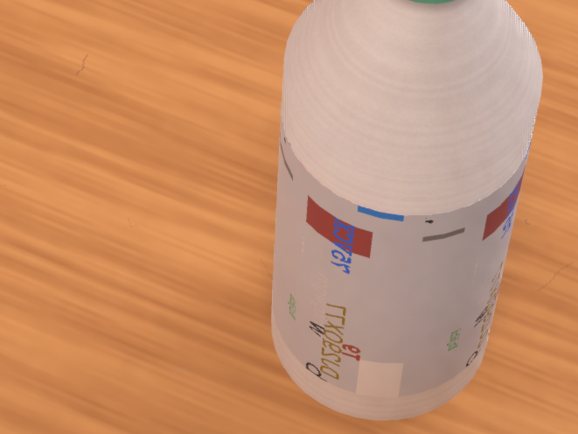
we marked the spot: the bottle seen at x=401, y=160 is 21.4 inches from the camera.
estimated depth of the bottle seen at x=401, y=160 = 21.4 inches.
